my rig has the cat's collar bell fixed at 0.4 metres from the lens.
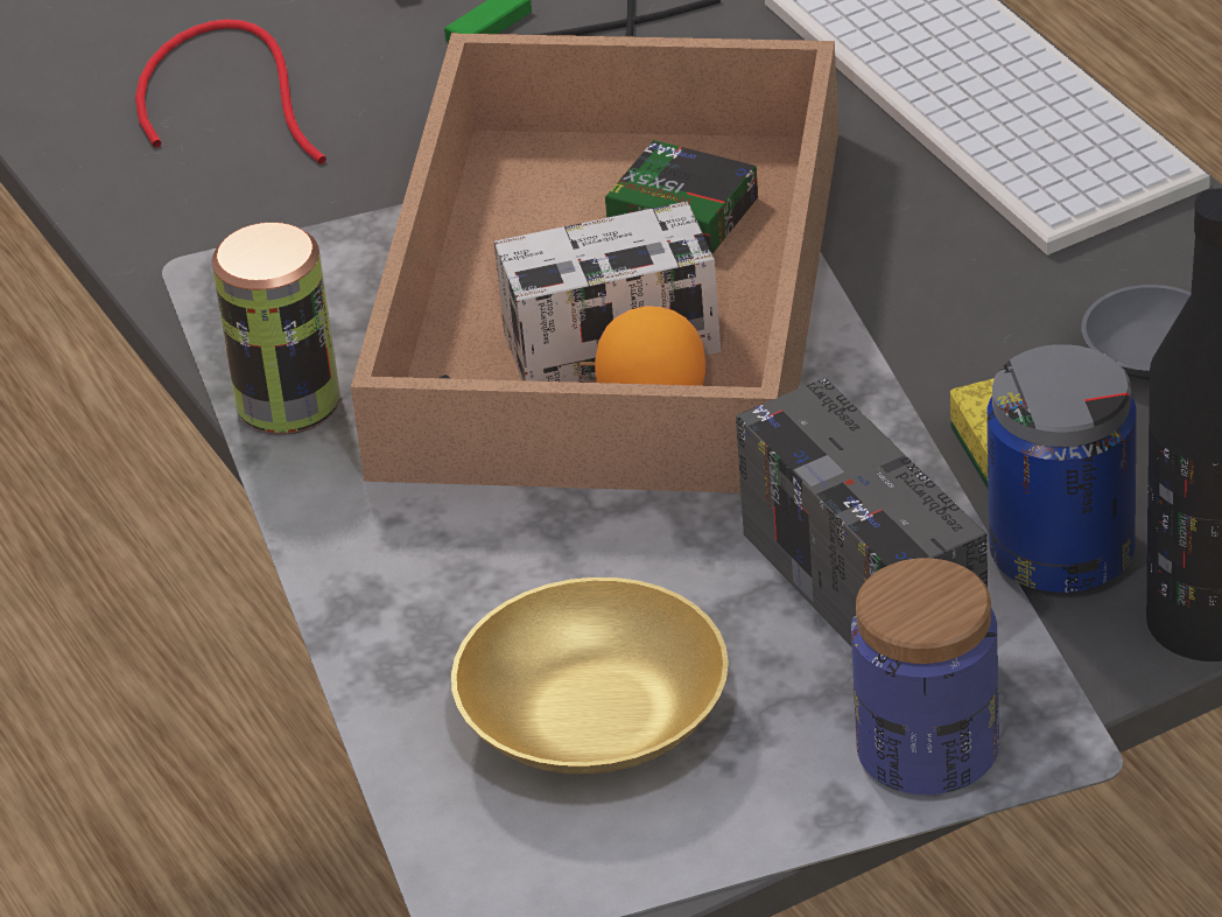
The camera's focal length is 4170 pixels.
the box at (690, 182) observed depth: 2.7 metres
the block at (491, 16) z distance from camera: 2.9 metres
